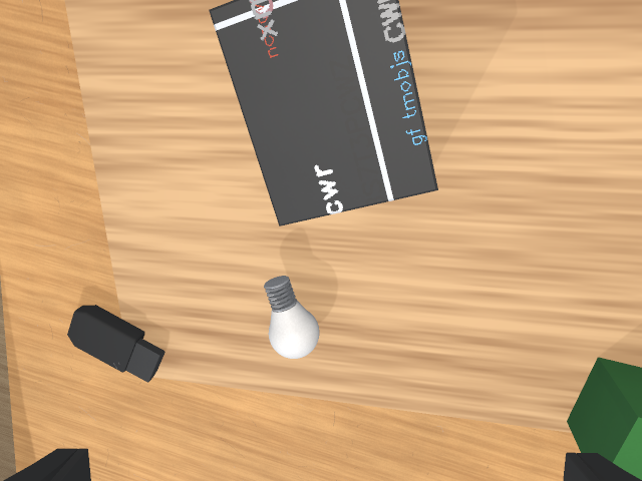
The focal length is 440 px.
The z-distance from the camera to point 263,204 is 19.2 cm.
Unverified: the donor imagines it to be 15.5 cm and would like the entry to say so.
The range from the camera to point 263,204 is 19.2 cm.
